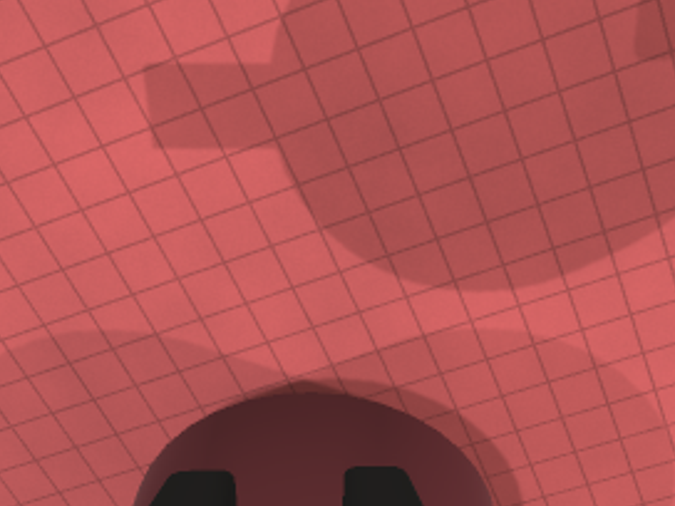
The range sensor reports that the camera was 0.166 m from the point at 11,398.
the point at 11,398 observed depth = 0.166 m
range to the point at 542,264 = 0.145 m
